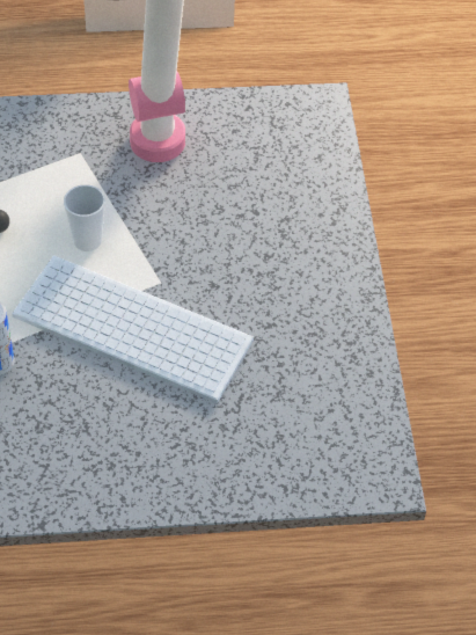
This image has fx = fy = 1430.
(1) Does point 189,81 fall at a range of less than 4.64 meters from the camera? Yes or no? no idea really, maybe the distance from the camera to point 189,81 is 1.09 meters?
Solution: yes
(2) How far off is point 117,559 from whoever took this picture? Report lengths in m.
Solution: ~2.9 meters
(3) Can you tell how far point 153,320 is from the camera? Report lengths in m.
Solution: ~2.24 meters
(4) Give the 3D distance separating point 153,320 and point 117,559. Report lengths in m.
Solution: ~0.83 meters
